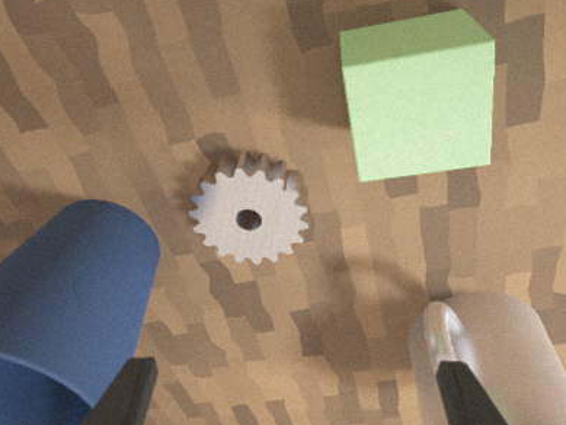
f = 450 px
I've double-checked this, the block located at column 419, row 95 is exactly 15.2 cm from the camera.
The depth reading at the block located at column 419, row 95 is 15.2 cm.
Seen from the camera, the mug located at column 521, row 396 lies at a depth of 21.1 cm.
